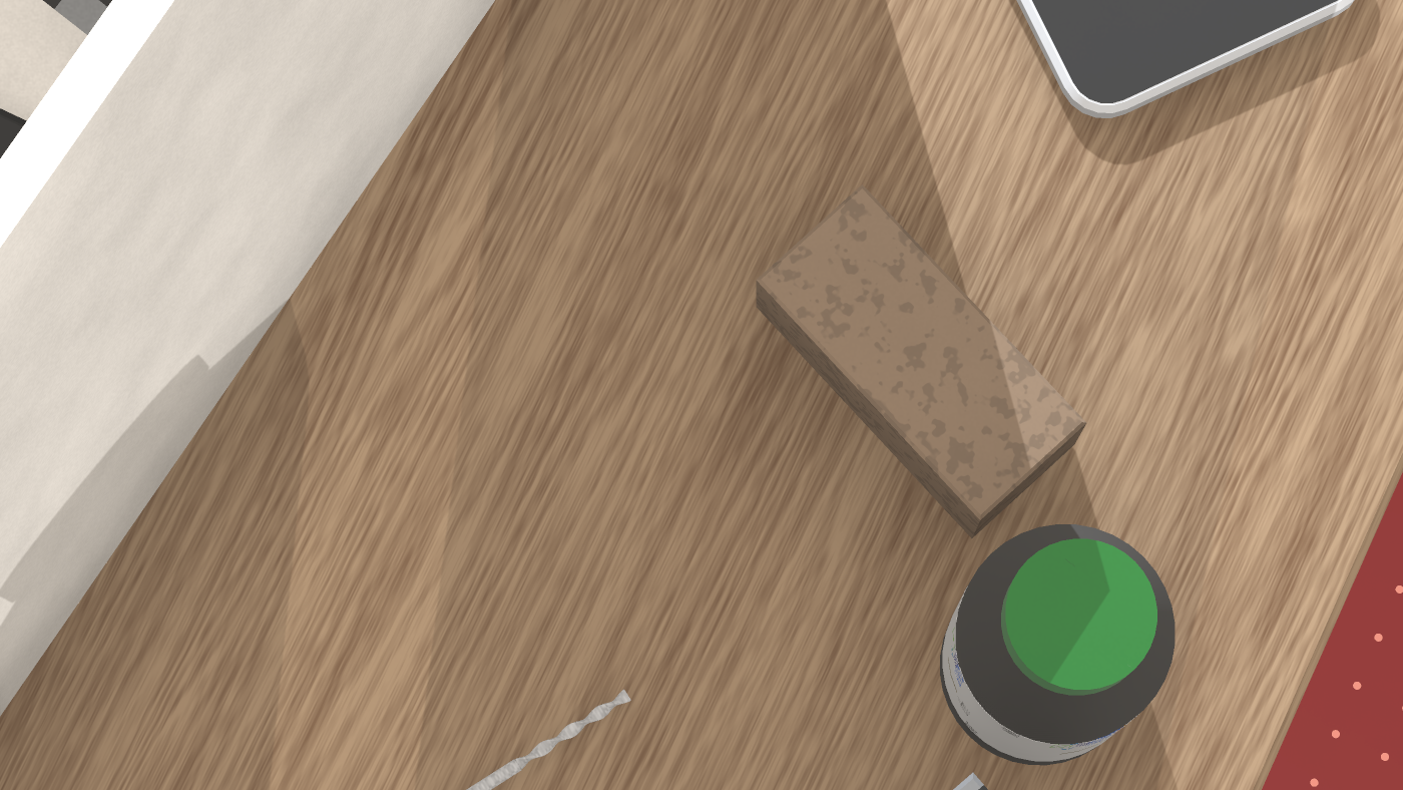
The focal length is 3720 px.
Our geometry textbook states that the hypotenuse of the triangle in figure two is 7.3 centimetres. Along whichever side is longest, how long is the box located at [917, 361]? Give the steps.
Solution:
Distance ≈ 82.6 cm
Edge pixels: (802, 237), (1031, 483)
Span in the image = √((1031 - 802)² + (483 - 237)²) = 336 px
Actual span = distance × span in the image / focal length = 82.6 × 336 / 3720 = 7.5 cm
